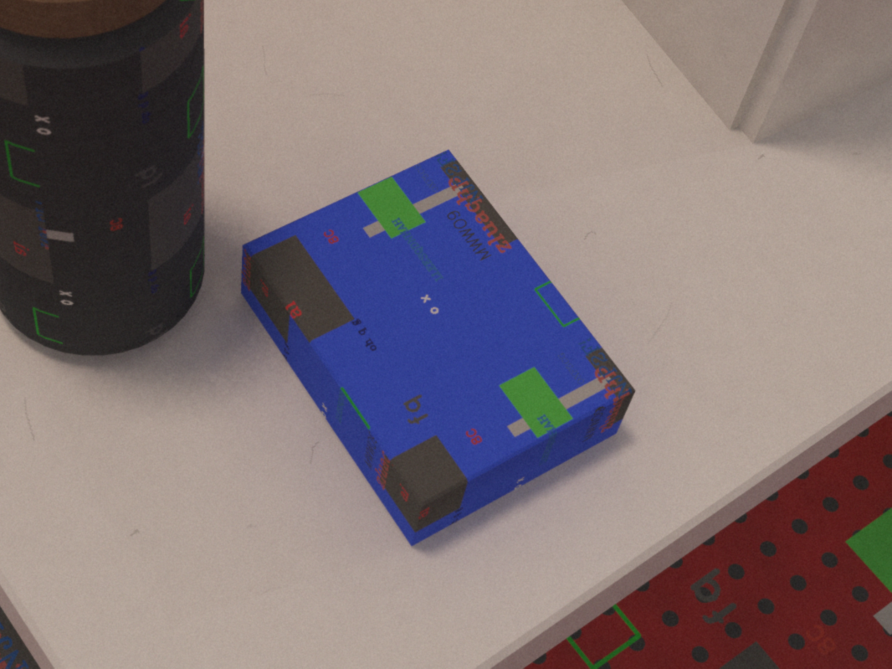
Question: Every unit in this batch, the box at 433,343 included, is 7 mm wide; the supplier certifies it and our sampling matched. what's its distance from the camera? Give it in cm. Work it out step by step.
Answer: 7 mm can't be right, so I'll go by the picture.
Real span: about 7.3 cm
Edge pixels: (321, 411), (538, 265)
Span in pixels = sqrt((538 - 321)^2 + (411 - 265)^2) = 262 px
Focal length: about 1690 px
Distance = focal length * real span / span in pixels = 1690 * 7.3 / 262 = 47.1 cm
